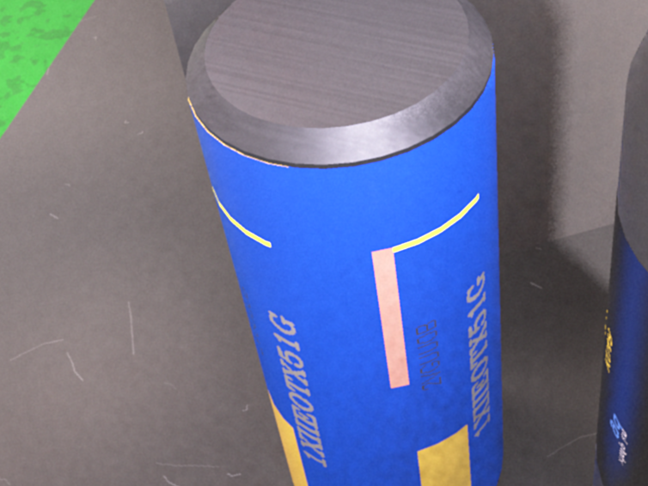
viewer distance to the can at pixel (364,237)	19.9 cm
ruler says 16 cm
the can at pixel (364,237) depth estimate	16 cm
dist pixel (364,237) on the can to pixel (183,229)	13.9 cm
